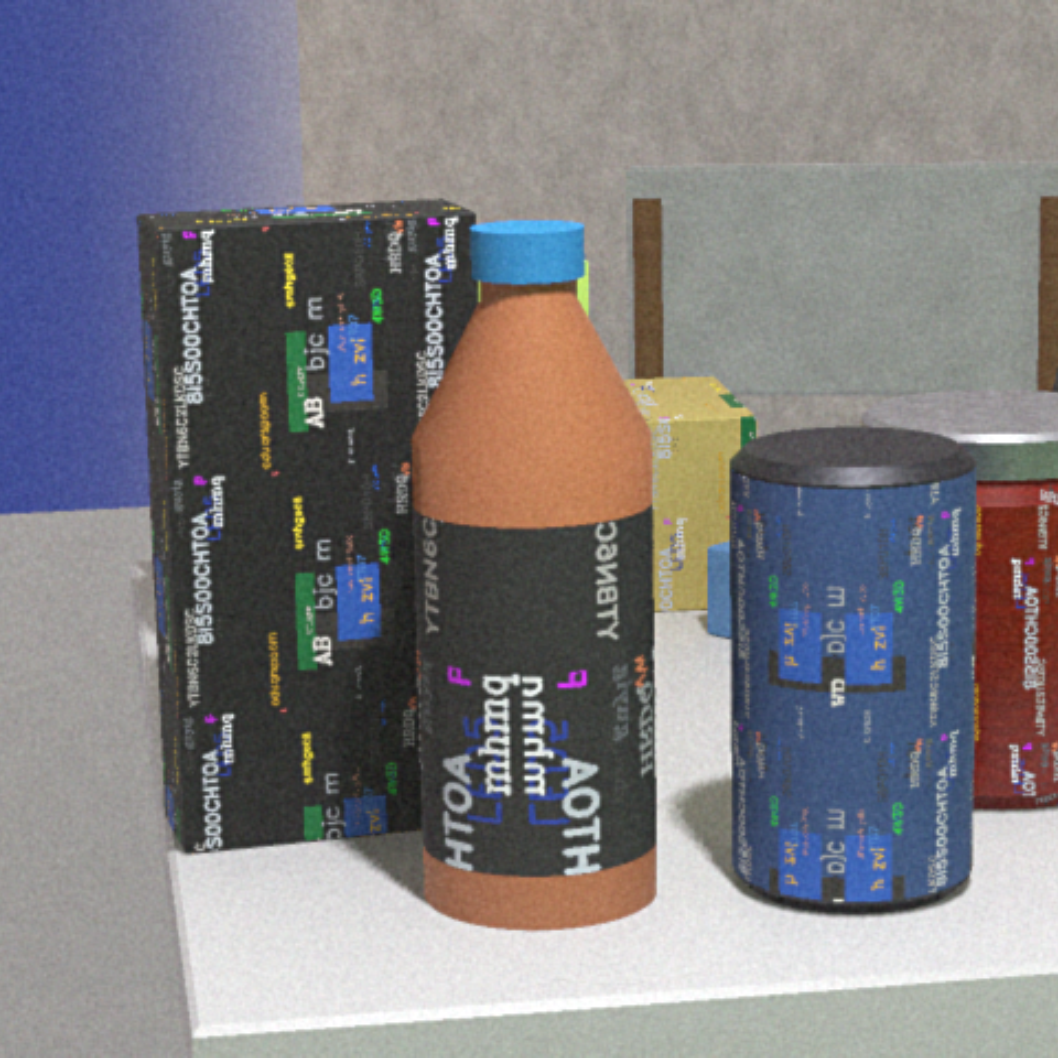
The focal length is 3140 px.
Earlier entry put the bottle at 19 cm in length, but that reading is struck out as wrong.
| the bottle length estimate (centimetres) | 18.7 |
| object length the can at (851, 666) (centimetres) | 13.1 |
